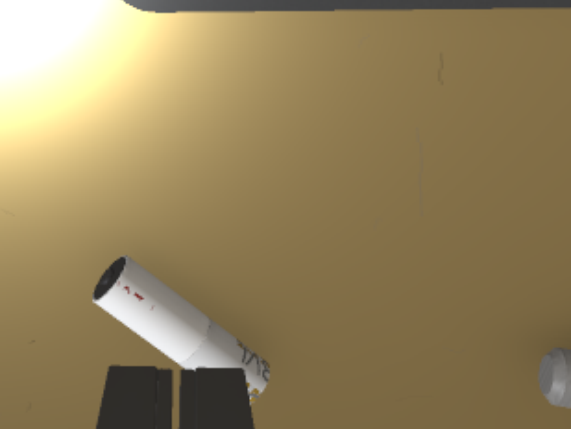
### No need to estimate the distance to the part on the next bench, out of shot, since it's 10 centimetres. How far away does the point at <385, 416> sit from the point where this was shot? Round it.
Depth: 23 centimetres.

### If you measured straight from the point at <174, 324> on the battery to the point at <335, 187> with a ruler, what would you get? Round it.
approx 5 centimetres

